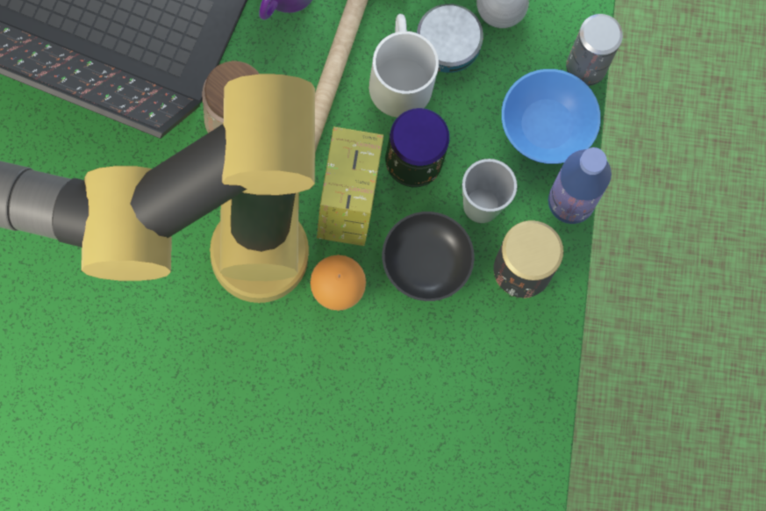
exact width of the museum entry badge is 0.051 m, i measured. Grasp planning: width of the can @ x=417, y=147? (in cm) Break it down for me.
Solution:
Distance ≈ 264.4 cm
Edge pixels: (388, 141), (444, 153)
Apparent span = sqrt((444 - 388)^2 + (153 - 141)^2) = 57 px
Focal length ≈ 2150 px
True span = distance * apparent span / focal length = 264.4 * 57 / 2150 = 7.0 cm
